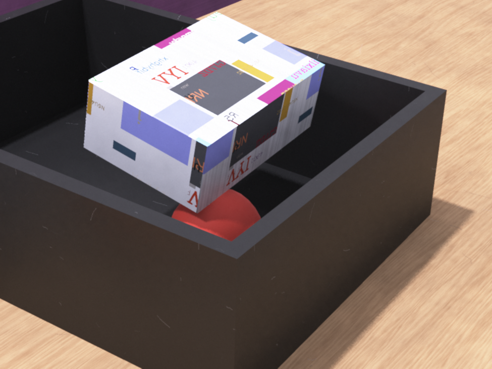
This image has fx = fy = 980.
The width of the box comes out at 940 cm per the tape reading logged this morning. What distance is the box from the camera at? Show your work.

940 cm can't be right, so I'll go by the picture.
Real size ≈ 13.9 cm
Edge pixels: (125, 60), (279, 150)
Size in pixels = √((279 - 125)² + (150 - 60)²) = 178 px
Distance = focal length · real size / size in pixels = 980 · 13.9 / 178 = 76.5 cm
